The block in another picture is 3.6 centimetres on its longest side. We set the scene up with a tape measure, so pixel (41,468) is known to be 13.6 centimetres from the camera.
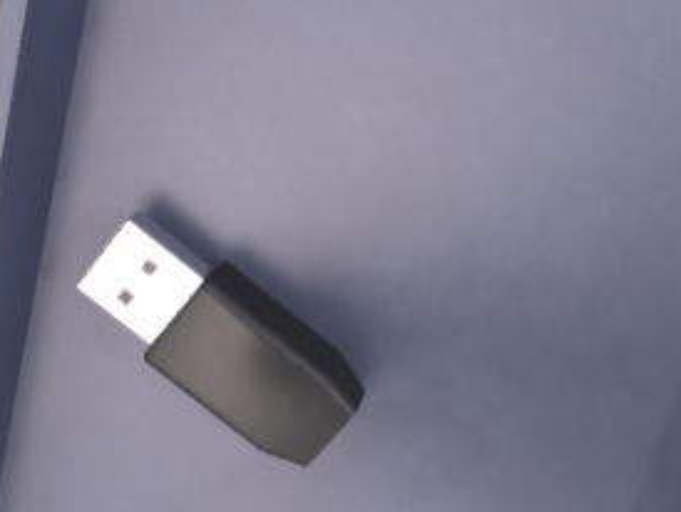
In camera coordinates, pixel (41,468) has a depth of 13.6 centimetres.
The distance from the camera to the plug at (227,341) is 11.9 centimetres.
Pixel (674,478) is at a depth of 12.3 centimetres.
